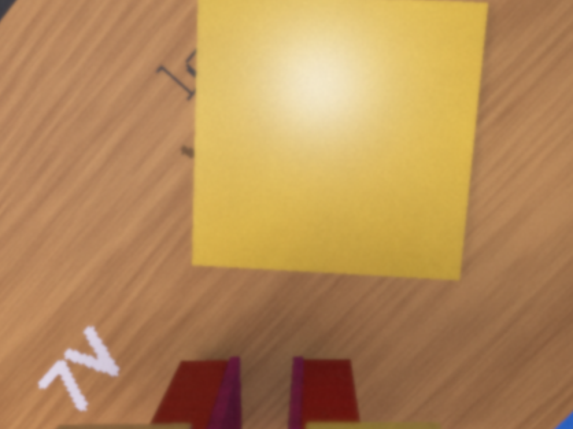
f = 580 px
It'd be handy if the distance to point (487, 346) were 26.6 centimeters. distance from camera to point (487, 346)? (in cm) ~12.2 cm
